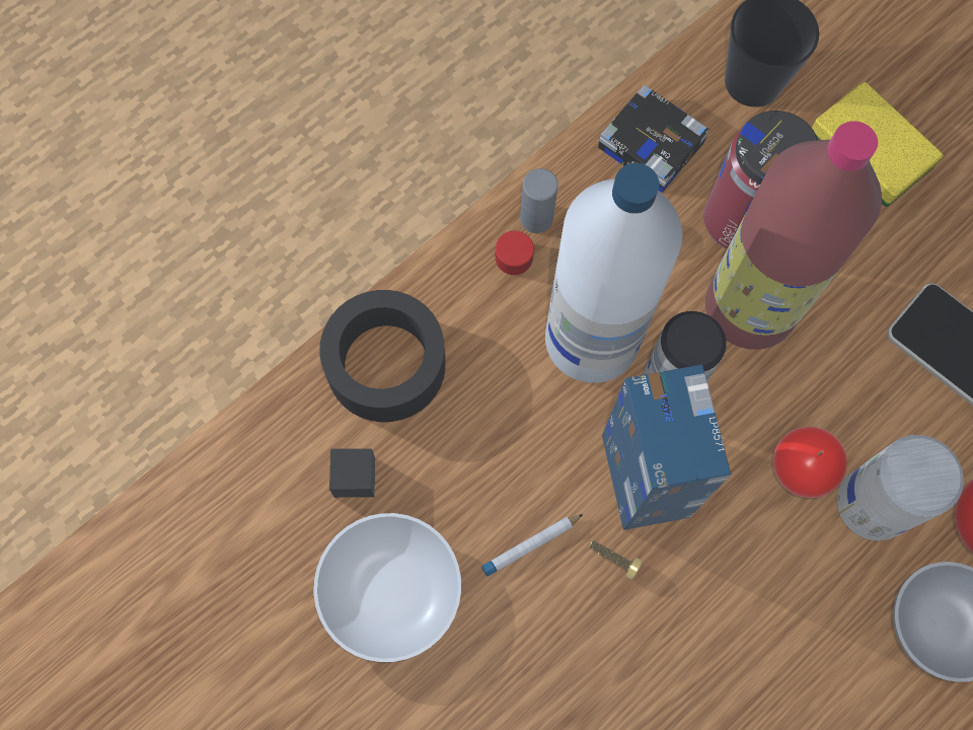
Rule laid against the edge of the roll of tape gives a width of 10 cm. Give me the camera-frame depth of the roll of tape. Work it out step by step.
Real size = 10.0 cm, as given
Edge pixels: (320, 355), (444, 355)
Size in pixels = 444 − 320 = 124 px
Focal length ≈ 1150 px
Distance = focal length × real size ÷ size in pixels = 1150 × 10.0 ÷ 124 = 92.7 cm
